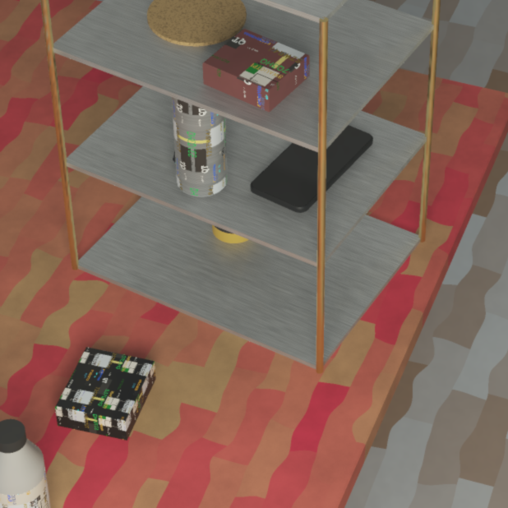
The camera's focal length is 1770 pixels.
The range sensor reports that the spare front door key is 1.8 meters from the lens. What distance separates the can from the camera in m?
1.79
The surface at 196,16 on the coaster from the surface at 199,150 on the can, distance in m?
0.14
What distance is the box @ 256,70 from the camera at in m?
1.72
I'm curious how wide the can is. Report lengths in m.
0.05
